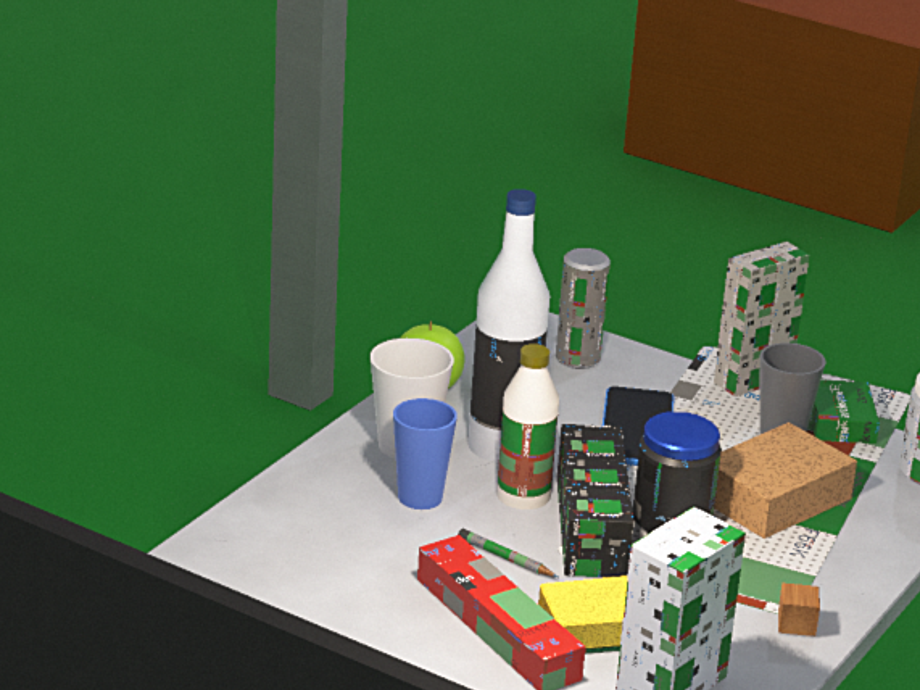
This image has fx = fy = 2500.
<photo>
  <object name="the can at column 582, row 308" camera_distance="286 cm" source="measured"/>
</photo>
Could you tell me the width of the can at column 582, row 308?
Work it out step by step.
Depth = 286.0 cm (given)
Opposite edges: (559, 306), (604, 310)
Size in the image = √((604 − 559)² + (310 − 306)²) = 45 px
Real size = depth × size in the image ÷ focal length = 286.0 × 45 ÷ 2500 = 5.1 cm
